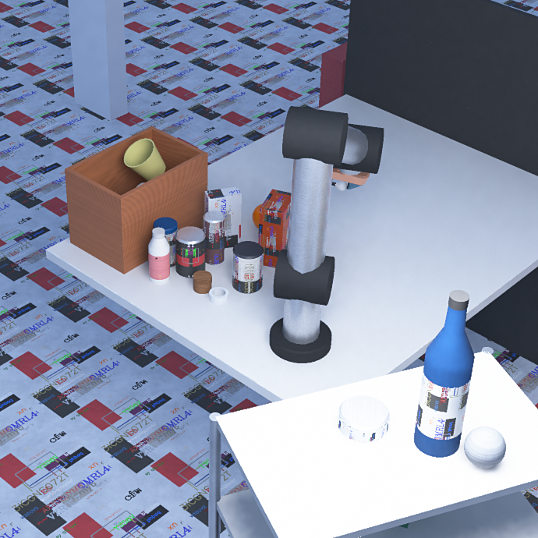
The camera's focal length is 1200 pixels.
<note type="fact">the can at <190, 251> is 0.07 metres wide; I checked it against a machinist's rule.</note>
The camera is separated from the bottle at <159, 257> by 2.8 metres.
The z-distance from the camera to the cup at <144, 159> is 2.98 metres.
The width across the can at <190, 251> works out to 0.07 metres.
